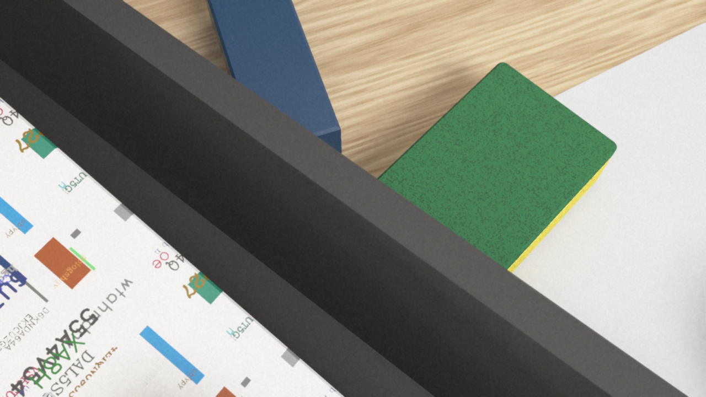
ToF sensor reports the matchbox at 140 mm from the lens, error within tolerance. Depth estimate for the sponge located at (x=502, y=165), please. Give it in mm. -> The distance from the camera to the sponge located at (x=502, y=165) is 297 millimeters.
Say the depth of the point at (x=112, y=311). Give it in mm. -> Along the camera's viewing axis, the point at (x=112, y=311) is 207 millimeters out.
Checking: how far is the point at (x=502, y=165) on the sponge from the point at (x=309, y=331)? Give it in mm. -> The direct distance between the point at (x=502, y=165) on the sponge and the point at (x=309, y=331) works out to 98 millimeters.
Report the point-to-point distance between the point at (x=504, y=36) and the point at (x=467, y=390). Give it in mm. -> From the point at (x=504, y=36) to the point at (x=467, y=390) it is 181 millimeters.
